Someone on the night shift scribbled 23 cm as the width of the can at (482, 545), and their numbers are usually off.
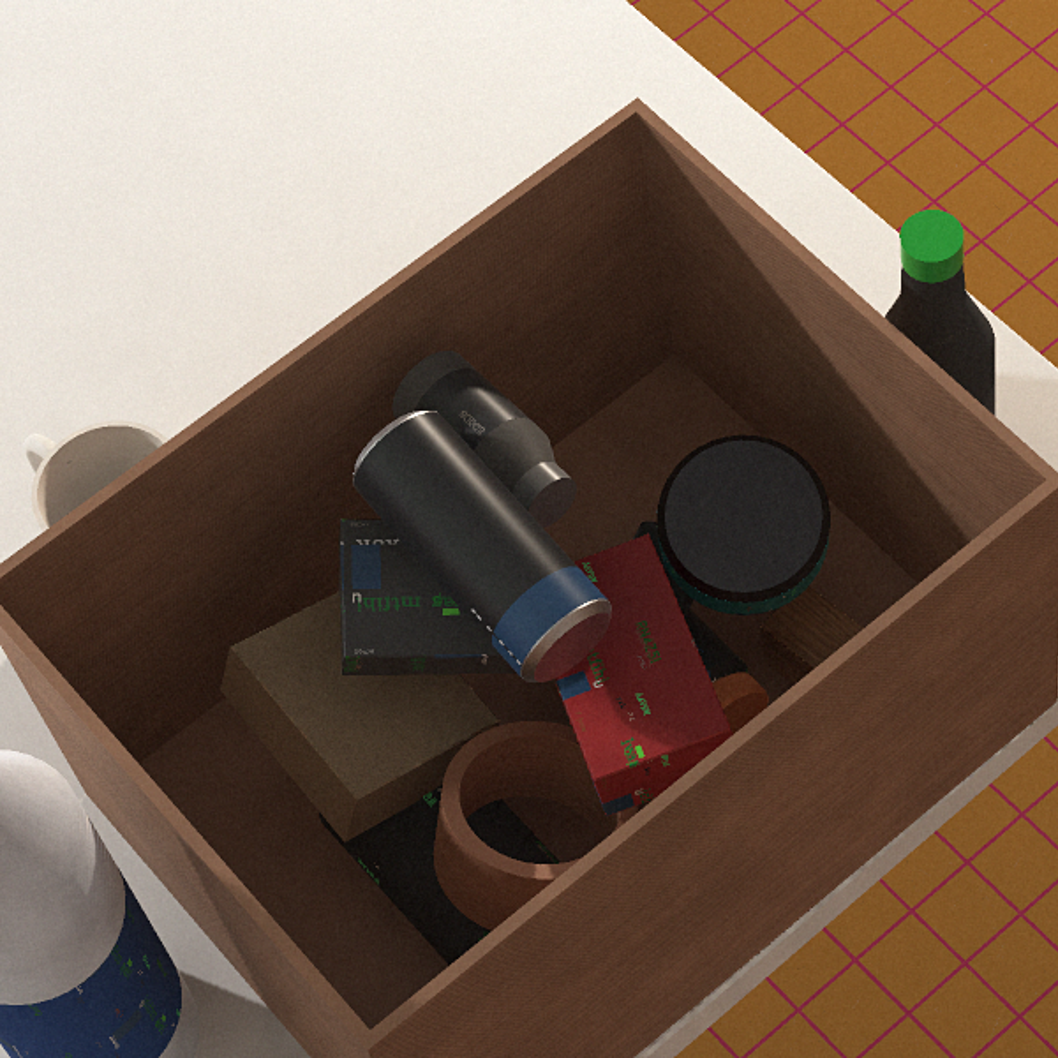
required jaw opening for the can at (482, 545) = 5 cm.
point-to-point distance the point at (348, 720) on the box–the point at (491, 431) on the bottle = 15 cm.
